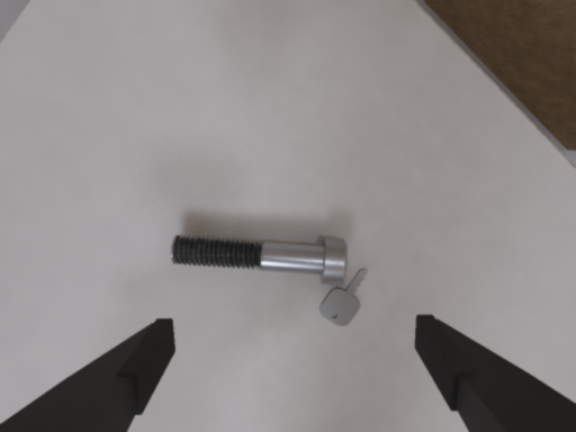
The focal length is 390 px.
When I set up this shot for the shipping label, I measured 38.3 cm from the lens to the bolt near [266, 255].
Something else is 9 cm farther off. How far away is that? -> 47.3 cm
